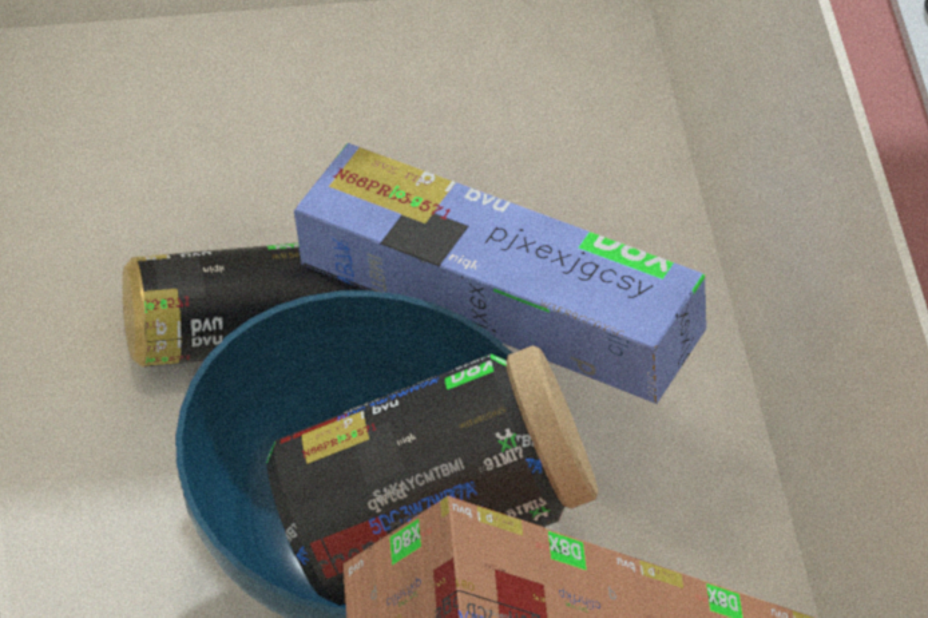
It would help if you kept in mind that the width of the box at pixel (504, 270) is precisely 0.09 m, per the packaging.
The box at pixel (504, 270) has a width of 0.09 m.
